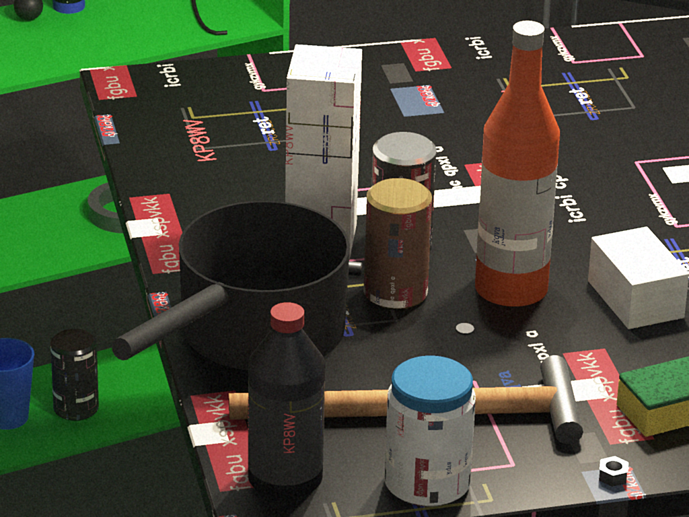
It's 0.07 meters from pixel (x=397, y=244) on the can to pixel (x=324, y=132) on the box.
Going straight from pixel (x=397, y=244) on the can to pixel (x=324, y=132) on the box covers 0.07 meters.
